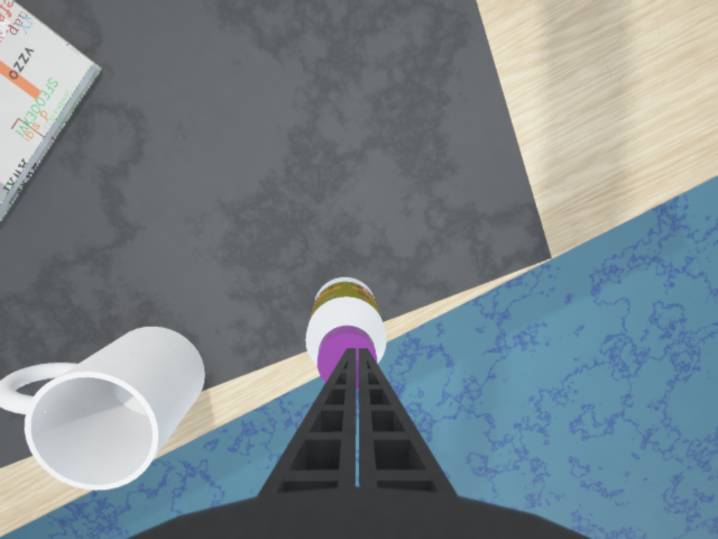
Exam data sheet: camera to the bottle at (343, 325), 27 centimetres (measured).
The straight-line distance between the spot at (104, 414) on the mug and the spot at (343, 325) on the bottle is 25 centimetres.
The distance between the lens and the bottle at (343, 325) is 27 centimetres.
